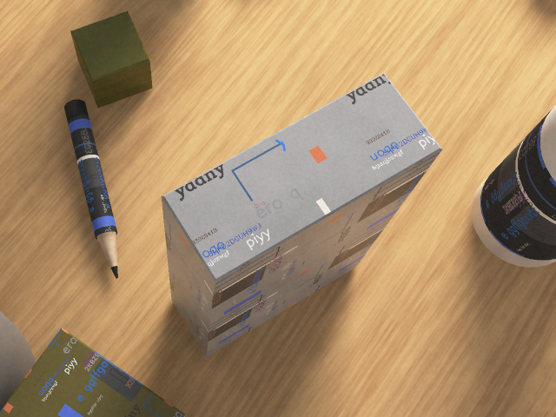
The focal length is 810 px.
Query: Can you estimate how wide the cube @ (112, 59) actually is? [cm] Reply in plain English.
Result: 3.7 centimeters, roughly.
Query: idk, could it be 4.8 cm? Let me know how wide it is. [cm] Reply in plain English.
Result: roughly 3.7 centimeters
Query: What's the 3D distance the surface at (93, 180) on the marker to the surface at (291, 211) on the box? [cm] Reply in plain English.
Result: About 19.3 centimeters, straight-line.
